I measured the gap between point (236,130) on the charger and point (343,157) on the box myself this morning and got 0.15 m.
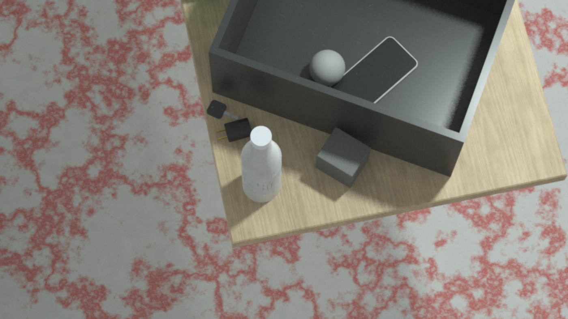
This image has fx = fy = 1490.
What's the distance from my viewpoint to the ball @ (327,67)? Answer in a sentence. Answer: That's 1.96 m.
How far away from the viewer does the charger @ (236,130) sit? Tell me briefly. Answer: 1.96 m from the camera.
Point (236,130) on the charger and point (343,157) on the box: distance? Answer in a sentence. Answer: I get 0.15 m.
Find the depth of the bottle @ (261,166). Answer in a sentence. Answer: It's 1.82 m away.
